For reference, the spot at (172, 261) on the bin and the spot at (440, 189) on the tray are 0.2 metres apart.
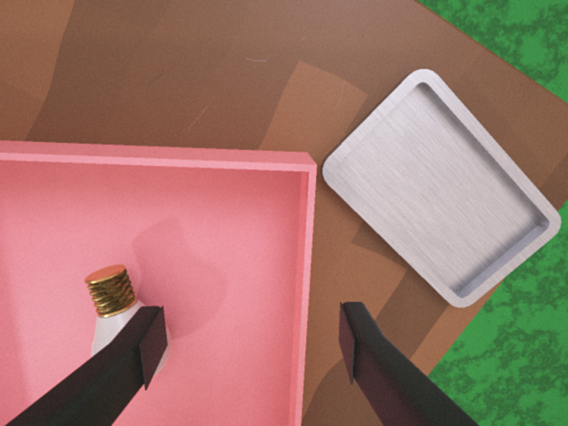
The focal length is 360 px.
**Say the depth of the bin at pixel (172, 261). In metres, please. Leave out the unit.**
0.265

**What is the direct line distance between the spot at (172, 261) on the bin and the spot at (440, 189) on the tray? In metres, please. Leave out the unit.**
0.2

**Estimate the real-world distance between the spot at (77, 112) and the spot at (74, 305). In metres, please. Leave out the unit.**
0.144

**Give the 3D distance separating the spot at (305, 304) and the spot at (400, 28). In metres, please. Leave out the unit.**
0.183

